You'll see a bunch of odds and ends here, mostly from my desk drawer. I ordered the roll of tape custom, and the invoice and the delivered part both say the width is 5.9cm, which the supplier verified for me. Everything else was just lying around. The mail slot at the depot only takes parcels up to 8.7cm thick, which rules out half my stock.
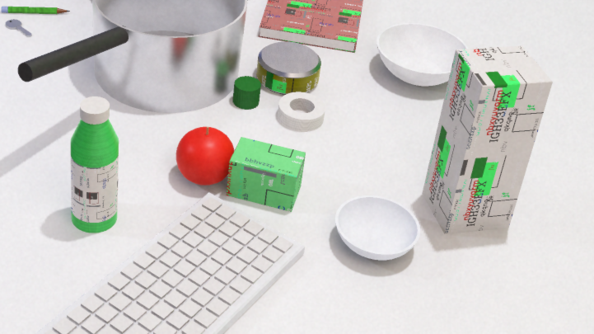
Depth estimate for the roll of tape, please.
About 124.2cm

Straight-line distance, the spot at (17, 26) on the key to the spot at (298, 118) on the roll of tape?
About 43.3cm

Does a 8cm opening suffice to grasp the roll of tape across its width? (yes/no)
Yes

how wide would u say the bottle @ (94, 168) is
About 4.8cm

